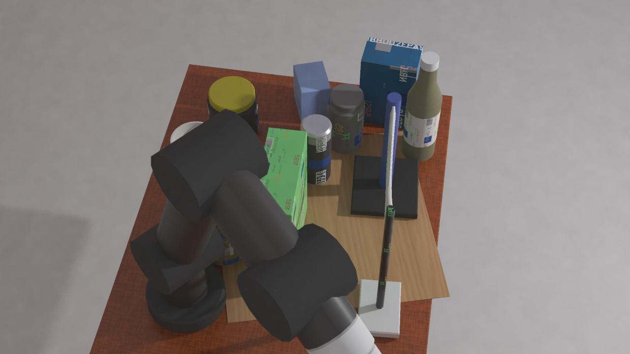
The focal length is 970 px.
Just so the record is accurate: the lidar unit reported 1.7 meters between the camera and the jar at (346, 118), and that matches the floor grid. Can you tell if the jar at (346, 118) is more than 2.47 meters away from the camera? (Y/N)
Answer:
N
